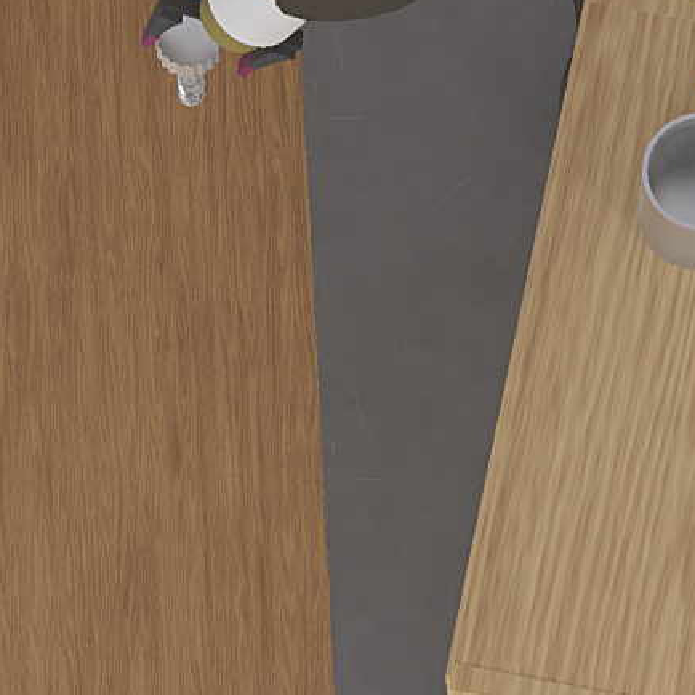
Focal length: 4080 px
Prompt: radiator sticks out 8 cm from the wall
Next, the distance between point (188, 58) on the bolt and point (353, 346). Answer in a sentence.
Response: Measured in 3D, the distance from point (188, 58) on the bolt to point (353, 346) is 35 cm.

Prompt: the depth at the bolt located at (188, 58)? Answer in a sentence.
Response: Seen from the camera, the bolt located at (188, 58) lies at a depth of 297 cm.

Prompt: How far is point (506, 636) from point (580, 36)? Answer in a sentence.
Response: The direct distance between point (506, 636) and point (580, 36) works out to 39 cm.

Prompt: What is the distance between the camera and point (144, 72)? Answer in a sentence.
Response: Point (144, 72) is at a depth of 419 cm.

